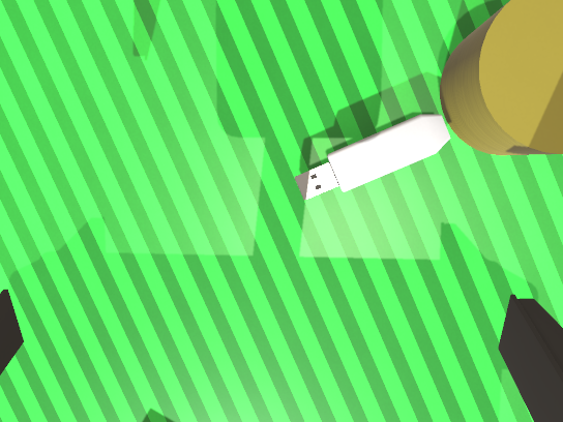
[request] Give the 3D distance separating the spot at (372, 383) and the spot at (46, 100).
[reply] approx 5.7 inches
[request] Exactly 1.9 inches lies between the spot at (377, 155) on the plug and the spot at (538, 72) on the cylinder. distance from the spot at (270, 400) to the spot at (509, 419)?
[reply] 3.1 inches
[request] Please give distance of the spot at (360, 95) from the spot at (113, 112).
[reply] It comes to 3.2 inches.
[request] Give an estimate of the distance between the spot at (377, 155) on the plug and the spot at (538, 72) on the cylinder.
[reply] The answer is 1.9 inches.
